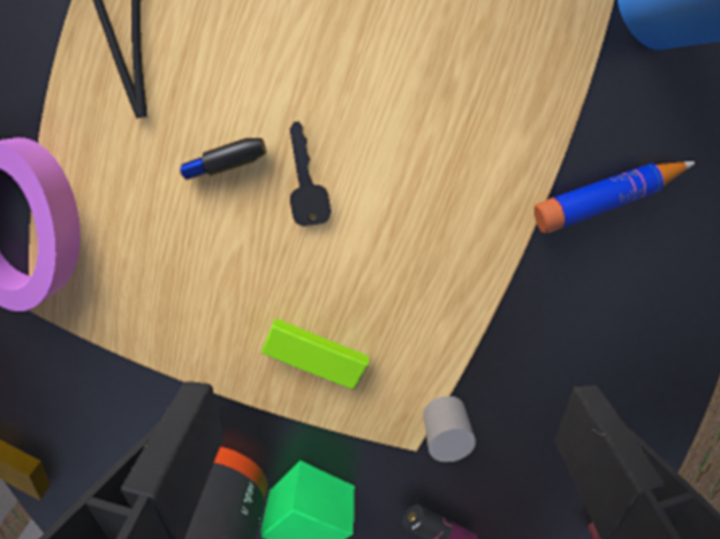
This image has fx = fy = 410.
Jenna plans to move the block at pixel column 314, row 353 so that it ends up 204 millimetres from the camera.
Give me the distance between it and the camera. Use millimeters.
210 millimetres

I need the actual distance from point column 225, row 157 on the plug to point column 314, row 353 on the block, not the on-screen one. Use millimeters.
108 millimetres

